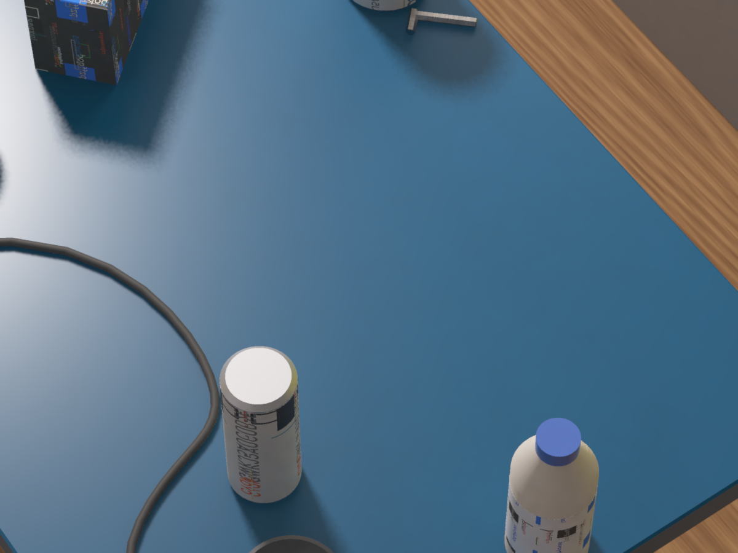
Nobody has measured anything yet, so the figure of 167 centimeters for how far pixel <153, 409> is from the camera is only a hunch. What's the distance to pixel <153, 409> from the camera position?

roughly 200 centimeters

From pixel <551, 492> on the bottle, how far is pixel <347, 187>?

roughly 38 centimeters

